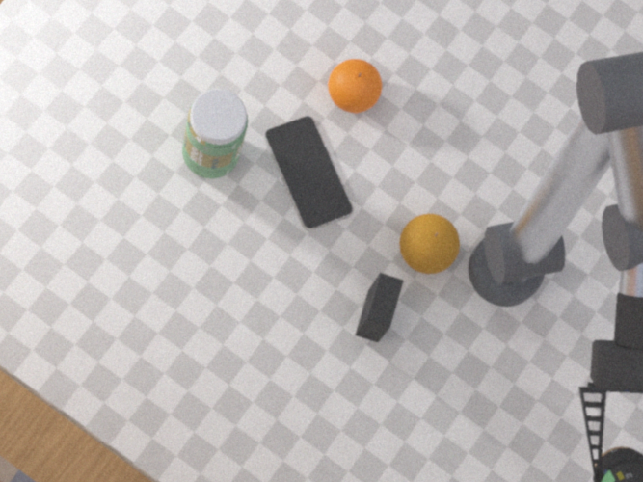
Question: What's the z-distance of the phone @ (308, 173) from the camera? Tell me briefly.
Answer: The phone @ (308, 173) is at a depth of 7.1 feet.

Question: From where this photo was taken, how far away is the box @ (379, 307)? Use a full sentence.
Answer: Relative to the camera, the box @ (379, 307) sits at a depth of 6.6 feet.

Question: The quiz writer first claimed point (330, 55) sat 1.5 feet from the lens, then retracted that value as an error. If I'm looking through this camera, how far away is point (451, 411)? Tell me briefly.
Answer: The camera sees point (451, 411) at a depth of 6.9 feet.

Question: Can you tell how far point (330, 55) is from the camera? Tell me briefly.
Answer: The distance from the camera to point (330, 55) is 7.3 feet.

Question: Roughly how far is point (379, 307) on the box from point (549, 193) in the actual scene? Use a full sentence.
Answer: The Euclidean distance from point (379, 307) on the box to point (549, 193) measures 1 foot.

